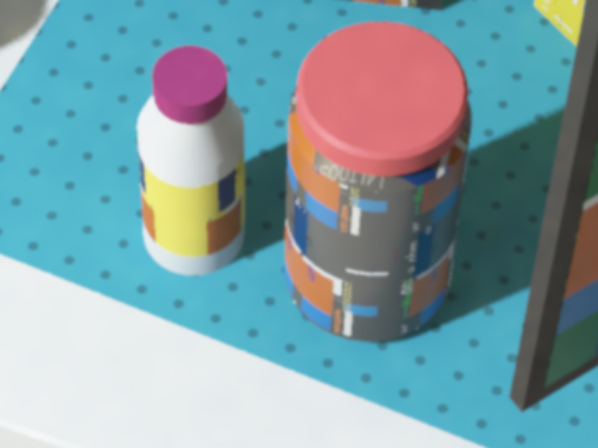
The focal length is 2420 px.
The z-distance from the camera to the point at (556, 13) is 113 centimetres.
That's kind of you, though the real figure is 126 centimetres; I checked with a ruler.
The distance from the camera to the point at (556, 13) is 126 centimetres.
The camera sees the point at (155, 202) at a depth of 114 centimetres.
